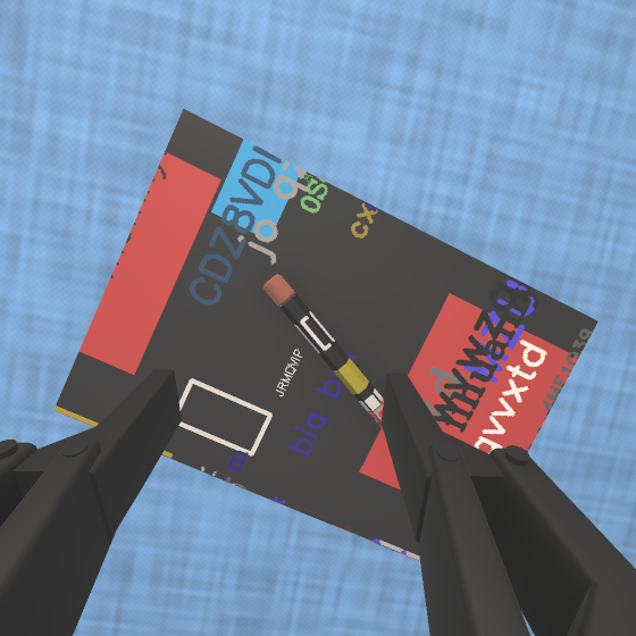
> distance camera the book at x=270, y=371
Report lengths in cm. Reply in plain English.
It's roughly 14.1 centimeters from the lens.
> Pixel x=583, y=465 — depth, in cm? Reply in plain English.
16.4 centimeters from the camera.
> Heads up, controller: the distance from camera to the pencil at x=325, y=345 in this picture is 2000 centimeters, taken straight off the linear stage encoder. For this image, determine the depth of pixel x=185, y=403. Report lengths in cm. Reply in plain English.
Somewhere near 14.1 centimeters.
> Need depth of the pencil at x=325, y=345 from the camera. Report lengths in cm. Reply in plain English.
I think there's been a mix-up: it looks like 13.3 centimeters, not 2000 centimeters.
